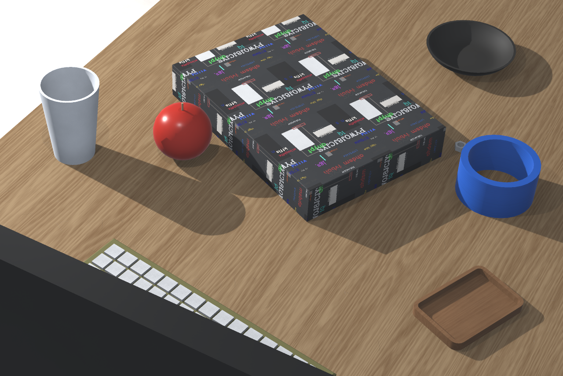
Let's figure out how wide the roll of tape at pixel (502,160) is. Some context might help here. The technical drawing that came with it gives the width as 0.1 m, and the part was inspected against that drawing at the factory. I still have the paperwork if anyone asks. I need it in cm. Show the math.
Physical size ≈ 10.0 cm (given)
So the width is 10.0 cm.
